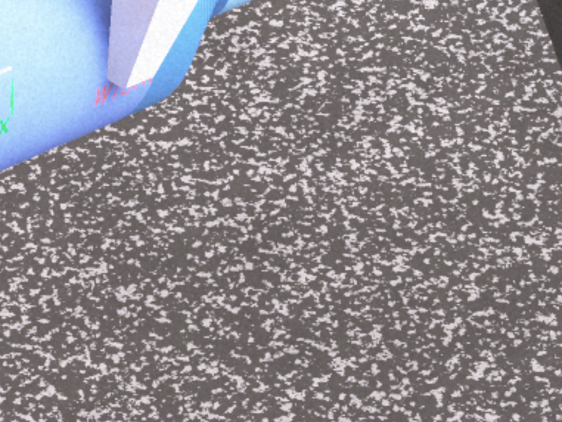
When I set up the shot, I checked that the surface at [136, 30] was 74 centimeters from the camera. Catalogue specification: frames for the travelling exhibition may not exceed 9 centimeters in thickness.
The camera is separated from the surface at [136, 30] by 74 centimeters.
